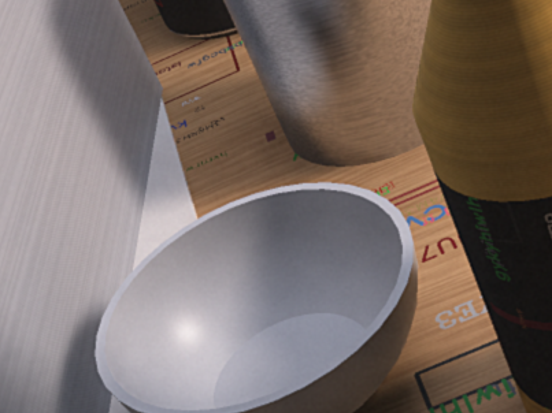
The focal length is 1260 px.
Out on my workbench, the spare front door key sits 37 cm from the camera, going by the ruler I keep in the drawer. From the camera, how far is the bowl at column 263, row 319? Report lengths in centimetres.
38.9 centimeters
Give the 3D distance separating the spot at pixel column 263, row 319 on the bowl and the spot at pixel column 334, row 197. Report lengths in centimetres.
4.6 centimeters
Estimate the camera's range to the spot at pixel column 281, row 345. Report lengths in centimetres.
37.9 centimeters
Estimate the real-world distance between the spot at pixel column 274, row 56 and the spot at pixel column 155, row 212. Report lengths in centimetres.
8 centimeters
